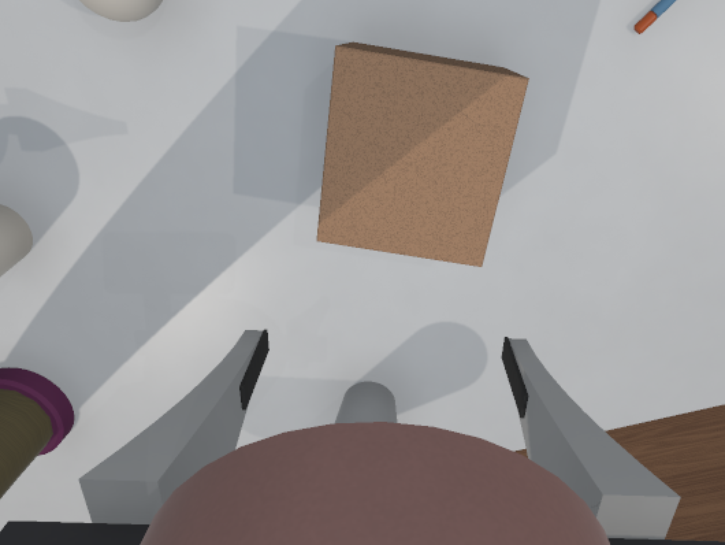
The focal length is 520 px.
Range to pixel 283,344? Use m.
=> 0.454
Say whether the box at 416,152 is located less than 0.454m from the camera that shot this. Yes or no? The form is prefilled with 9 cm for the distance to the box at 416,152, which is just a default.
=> Yes
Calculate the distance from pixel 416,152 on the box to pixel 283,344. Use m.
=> 0.231
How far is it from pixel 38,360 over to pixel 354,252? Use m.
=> 0.308
